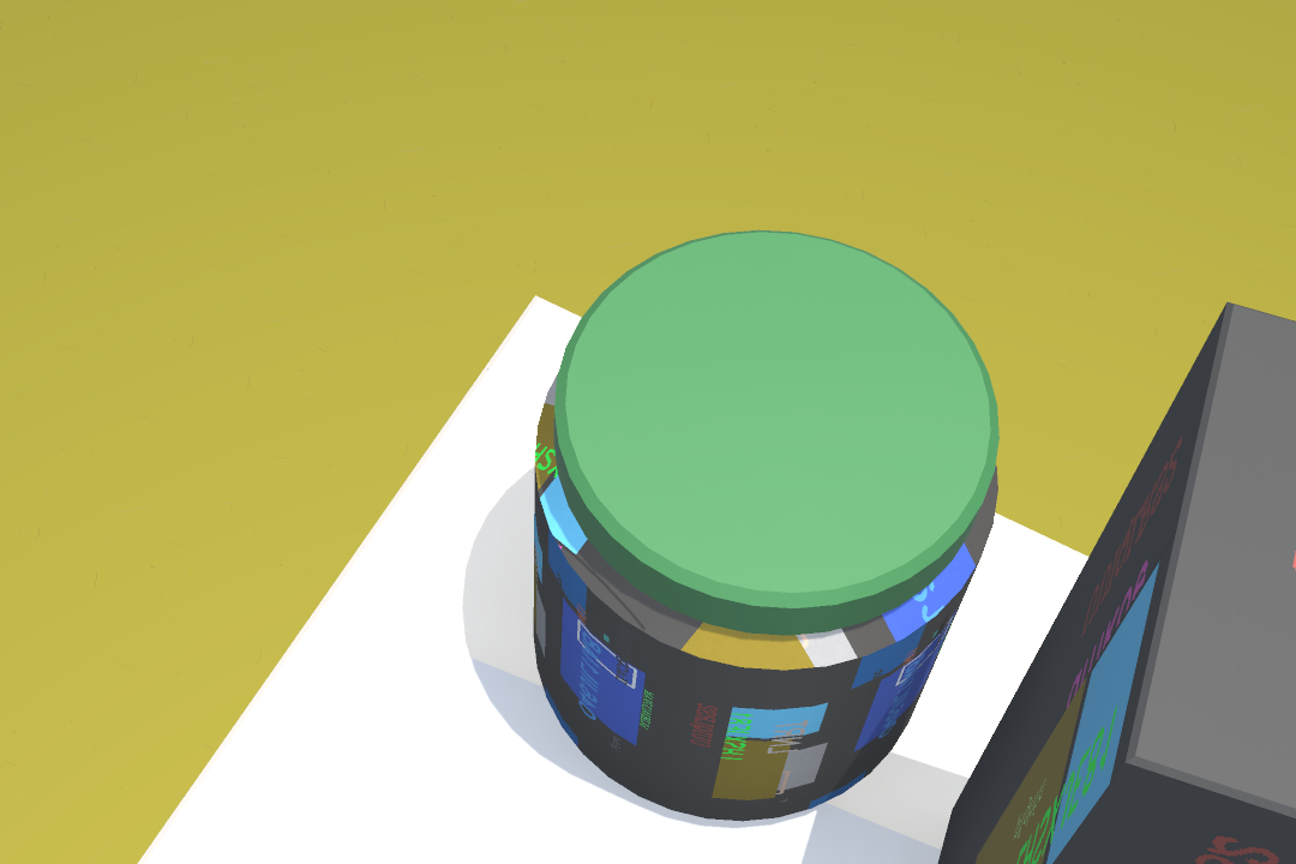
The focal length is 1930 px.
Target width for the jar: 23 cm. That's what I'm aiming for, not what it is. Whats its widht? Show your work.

Distance from the camera ≈ 36.3 cm
Edges: (534, 520), (990, 531)
Span in pixels = √((990 − 534)² + (531 − 520)²) = 456 px
Actual span = distance from the camera × span in pixels / focal length = 36.3 × 456 / 1930 = 8.6 cm
